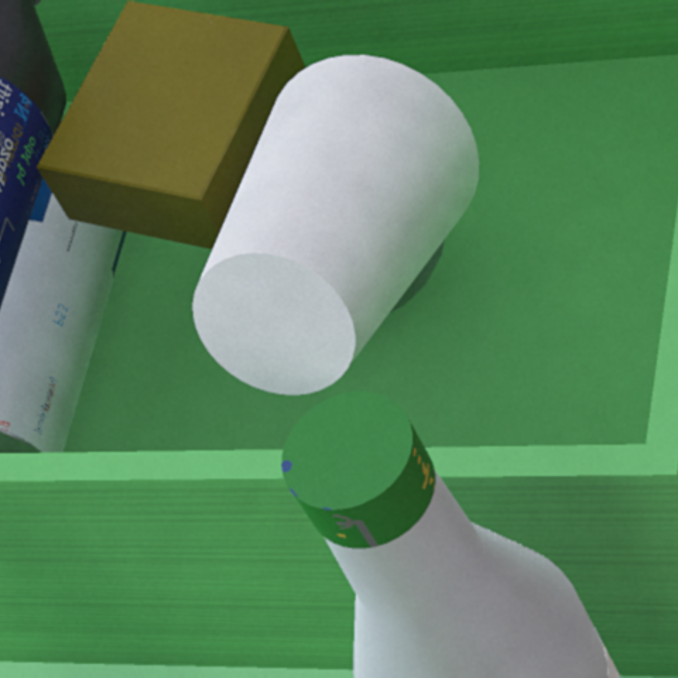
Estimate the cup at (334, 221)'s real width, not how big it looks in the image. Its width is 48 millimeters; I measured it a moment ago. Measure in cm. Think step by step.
Physical span ≈ 4.8 cm (given)
Answer: 4.8 cm
